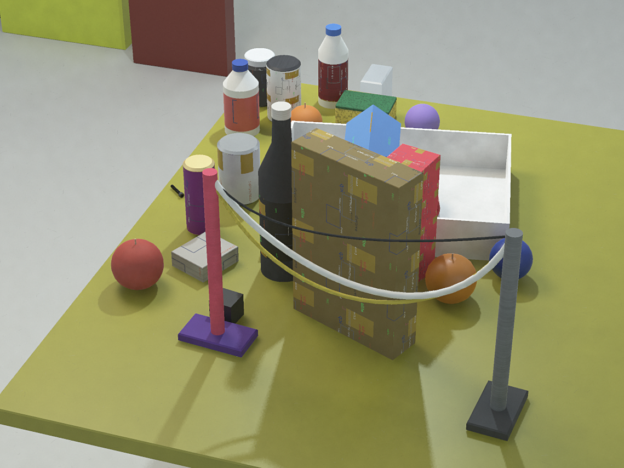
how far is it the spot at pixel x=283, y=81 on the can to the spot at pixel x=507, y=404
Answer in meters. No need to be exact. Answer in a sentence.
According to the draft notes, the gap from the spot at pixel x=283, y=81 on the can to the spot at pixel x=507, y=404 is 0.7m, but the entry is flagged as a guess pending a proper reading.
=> A string stretched from the spot at pixel x=283, y=81 on the can to the spot at pixel x=507, y=404 would measure 0.9m.
